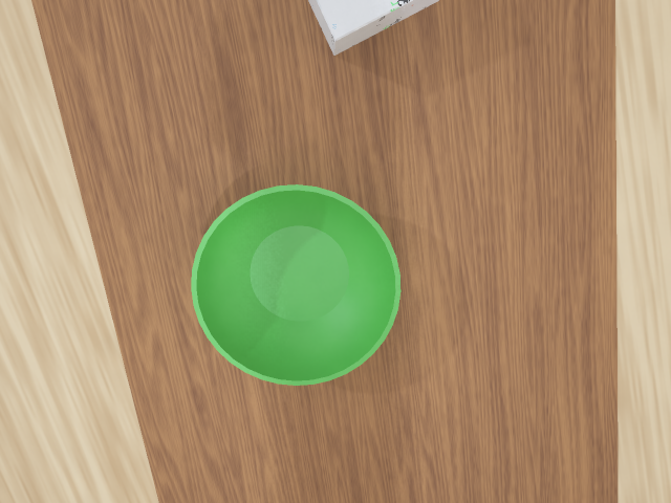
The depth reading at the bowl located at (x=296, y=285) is 305 mm.
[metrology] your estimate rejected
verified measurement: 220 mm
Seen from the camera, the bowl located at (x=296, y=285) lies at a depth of 220 mm.
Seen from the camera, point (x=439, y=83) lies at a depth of 204 mm.
